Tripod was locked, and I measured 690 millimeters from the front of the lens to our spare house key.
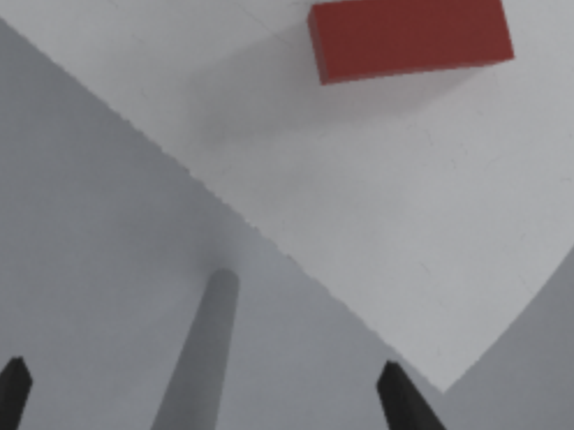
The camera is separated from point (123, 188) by 1115 millimeters.
